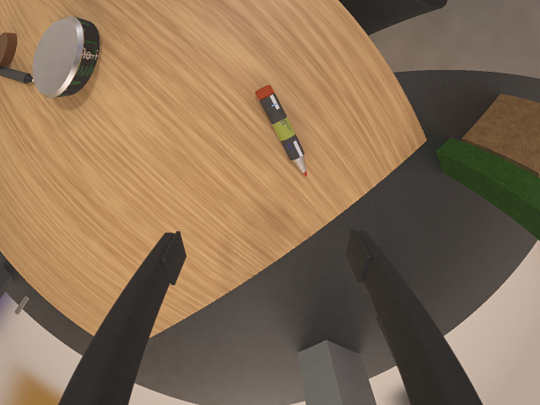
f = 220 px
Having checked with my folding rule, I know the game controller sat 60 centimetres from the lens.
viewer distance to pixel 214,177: 20.3 centimetres
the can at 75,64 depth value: 10.8 centimetres
